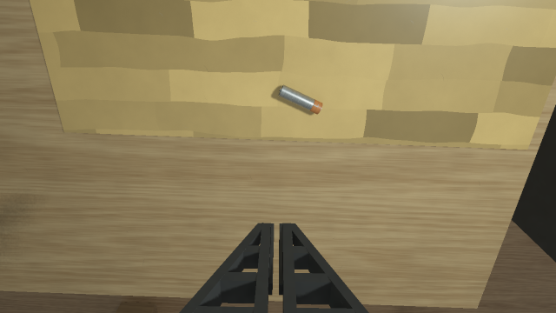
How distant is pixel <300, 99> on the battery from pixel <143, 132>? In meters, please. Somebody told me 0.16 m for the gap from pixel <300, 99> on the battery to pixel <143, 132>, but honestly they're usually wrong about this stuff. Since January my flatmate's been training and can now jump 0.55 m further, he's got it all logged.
0.2

